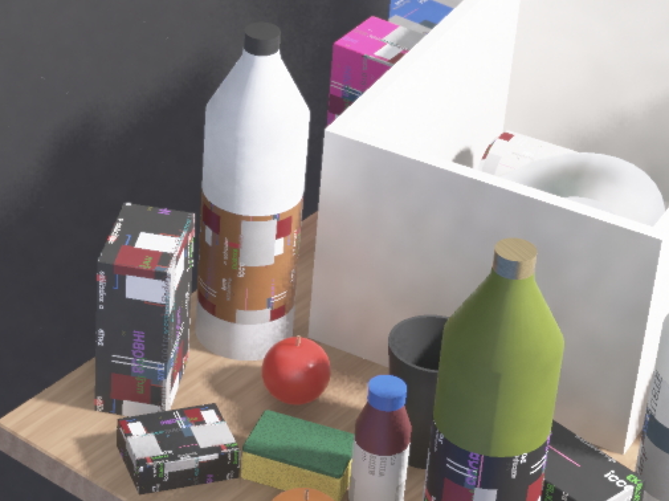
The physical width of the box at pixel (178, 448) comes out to 10 centimeters.
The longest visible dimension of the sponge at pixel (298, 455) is 9 centimeters.
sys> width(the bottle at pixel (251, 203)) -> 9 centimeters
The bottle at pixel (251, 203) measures 9 centimeters across.
